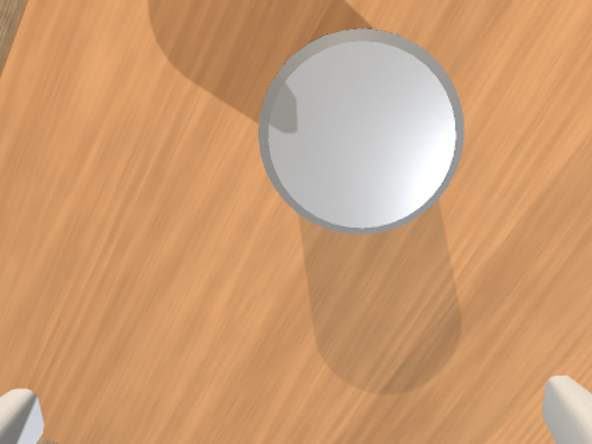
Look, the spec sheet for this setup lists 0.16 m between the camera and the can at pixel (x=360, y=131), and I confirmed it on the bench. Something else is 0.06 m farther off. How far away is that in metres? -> 0.22 m
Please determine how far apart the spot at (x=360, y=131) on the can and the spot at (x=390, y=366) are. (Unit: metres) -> Roughly 0.176 m
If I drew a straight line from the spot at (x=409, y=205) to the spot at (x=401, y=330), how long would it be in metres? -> Roughly 0.139 m
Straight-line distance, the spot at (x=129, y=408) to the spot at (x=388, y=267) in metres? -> Roughly 0.167 m
